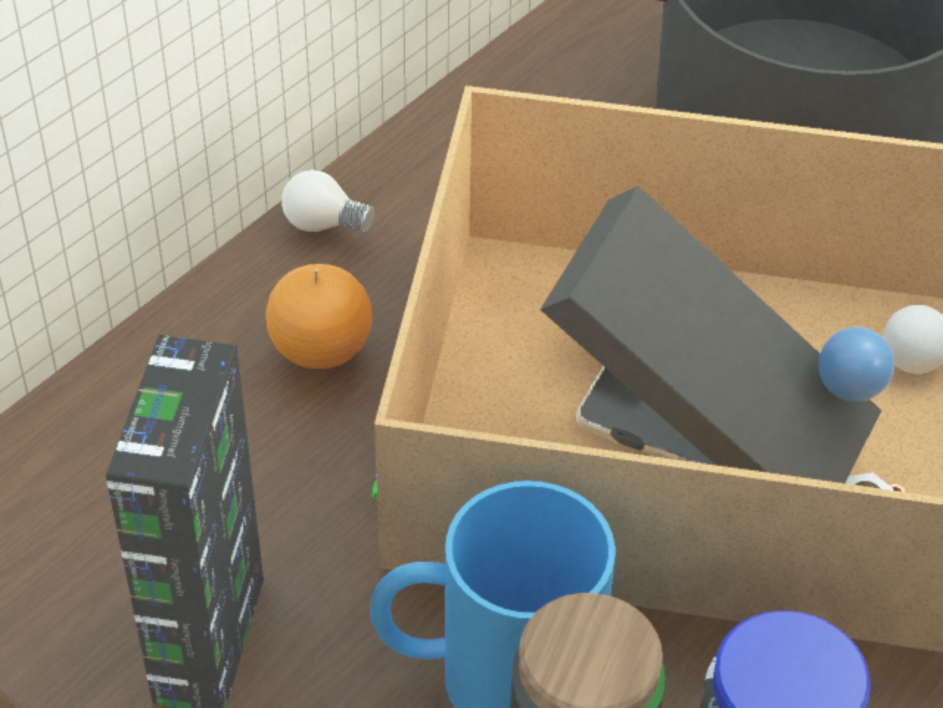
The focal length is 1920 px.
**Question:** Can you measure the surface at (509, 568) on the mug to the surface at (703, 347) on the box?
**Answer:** roughly 6 inches

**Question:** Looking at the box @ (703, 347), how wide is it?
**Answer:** About 3.3 inches across.

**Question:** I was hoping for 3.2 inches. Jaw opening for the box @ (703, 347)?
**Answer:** I'd say 3.3 inches.

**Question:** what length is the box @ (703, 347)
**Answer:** It's about 7.6 inches long.

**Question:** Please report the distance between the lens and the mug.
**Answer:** Approximately 38.6 inches.

